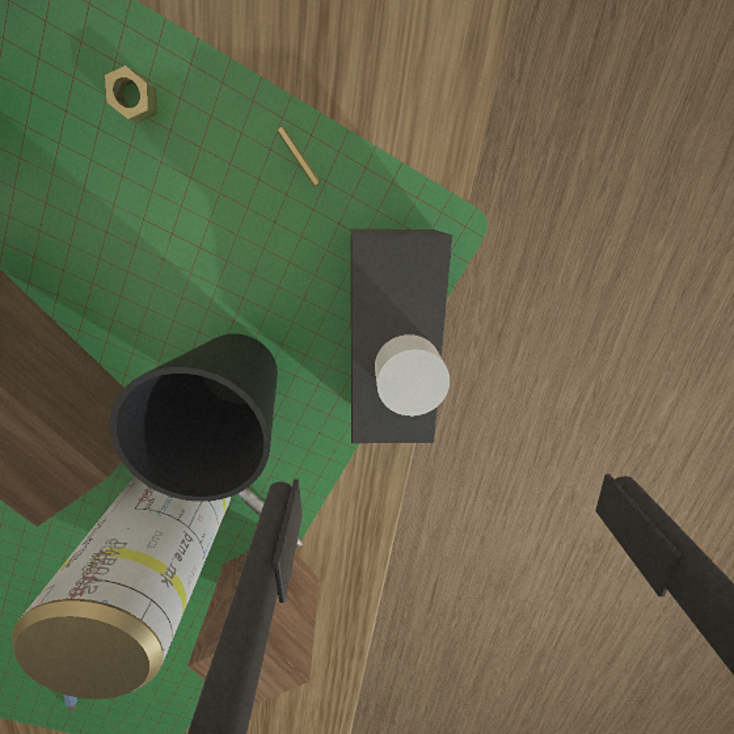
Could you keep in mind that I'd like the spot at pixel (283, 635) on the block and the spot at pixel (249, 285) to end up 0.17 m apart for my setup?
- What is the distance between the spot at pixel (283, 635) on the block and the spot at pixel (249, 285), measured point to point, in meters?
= 0.227
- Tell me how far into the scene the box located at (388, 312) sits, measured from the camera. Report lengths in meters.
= 0.2
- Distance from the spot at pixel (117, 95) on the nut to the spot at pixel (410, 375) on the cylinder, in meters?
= 0.2
